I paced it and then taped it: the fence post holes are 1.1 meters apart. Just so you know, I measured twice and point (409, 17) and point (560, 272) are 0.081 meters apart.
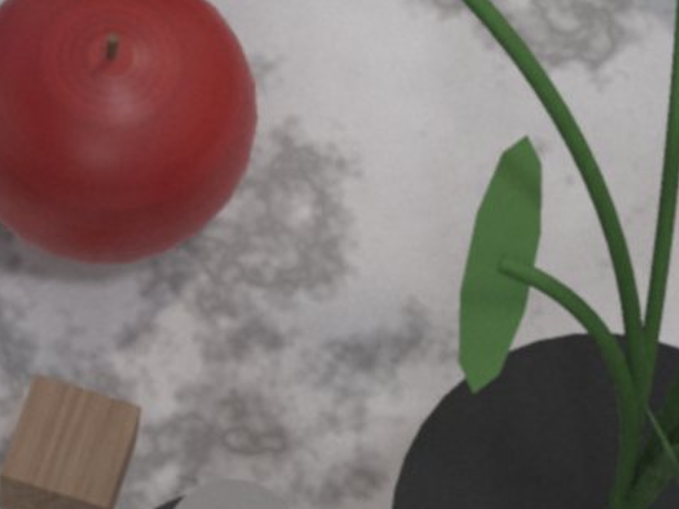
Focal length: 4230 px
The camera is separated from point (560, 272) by 1.097 meters.
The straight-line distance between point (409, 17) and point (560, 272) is 0.081 meters.
